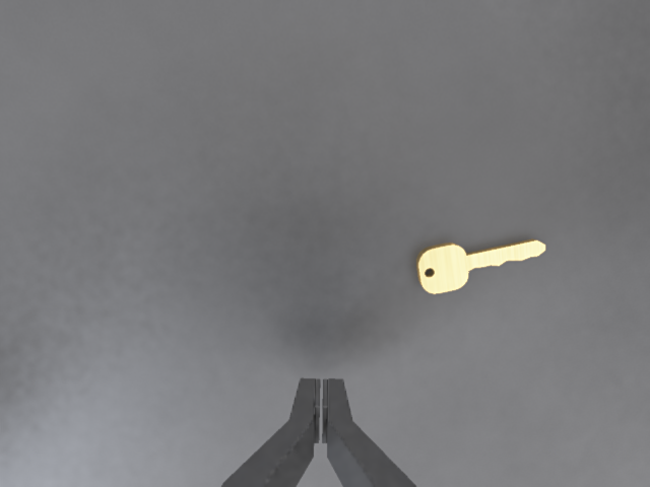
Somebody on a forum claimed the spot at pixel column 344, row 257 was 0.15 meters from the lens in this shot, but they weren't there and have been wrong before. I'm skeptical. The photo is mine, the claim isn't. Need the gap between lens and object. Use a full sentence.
The camera sees the spot at pixel column 344, row 257 at a depth of 0.132 meters.
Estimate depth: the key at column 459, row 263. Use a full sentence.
Relative to the camera, the key at column 459, row 263 sits at a depth of 0.13 meters.
